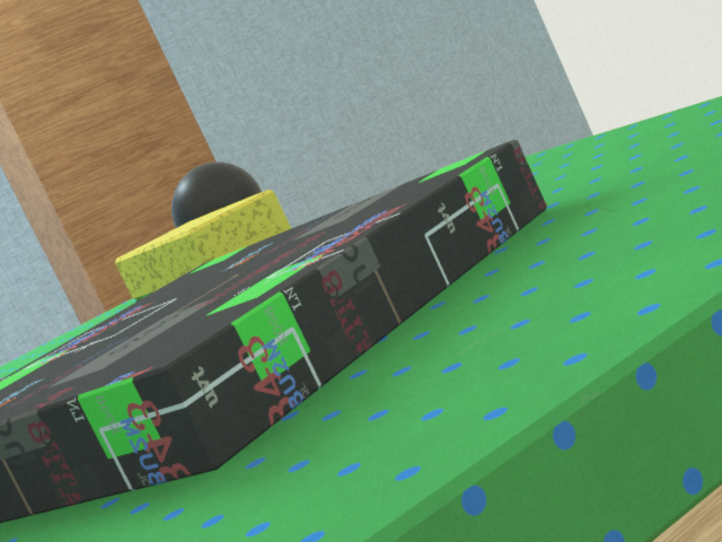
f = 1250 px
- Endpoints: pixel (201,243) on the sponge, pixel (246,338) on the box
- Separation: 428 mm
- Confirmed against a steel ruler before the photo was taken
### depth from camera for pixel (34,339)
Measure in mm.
Roughly 3522 mm.

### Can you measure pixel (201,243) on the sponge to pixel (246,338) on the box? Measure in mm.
428 mm.

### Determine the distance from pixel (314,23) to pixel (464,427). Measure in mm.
Roughly 4557 mm.

